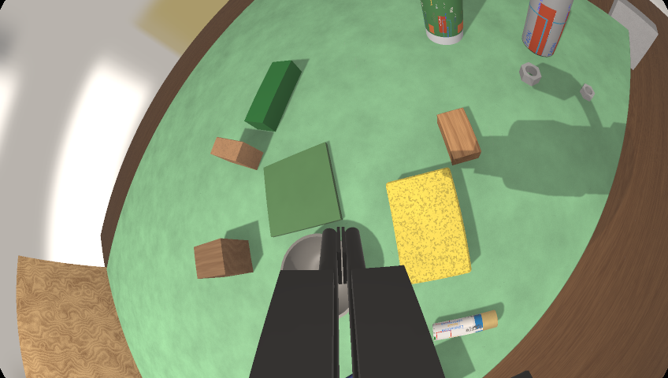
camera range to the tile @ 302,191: 29 centimeters
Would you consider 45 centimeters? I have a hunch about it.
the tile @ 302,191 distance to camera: 29 centimeters
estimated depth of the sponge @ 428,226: 20 centimeters
